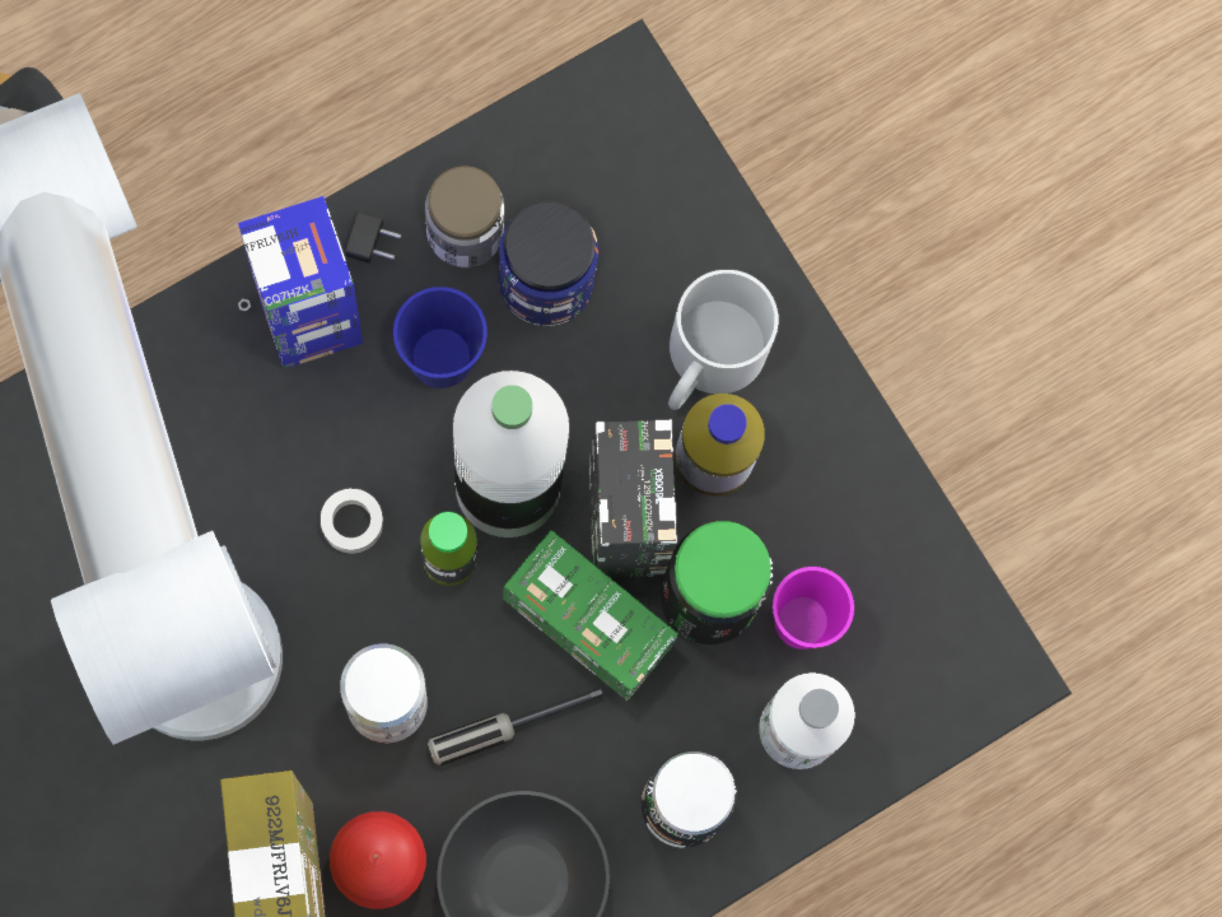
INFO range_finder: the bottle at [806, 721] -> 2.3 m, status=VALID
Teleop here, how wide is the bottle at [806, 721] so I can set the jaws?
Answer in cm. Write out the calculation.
Distance from the camera = 230.0 cm (from the question)
Edges: (778, 692), (835, 750)
Size in pixels = sqrt((835 - 778)^2 + (750 - 692)^2) = 81 px
Focal length: about 2950 px
True size = distance from the camera * size in pixels / focal length = 230.0 * 81 / 2950 = 6.3 cm
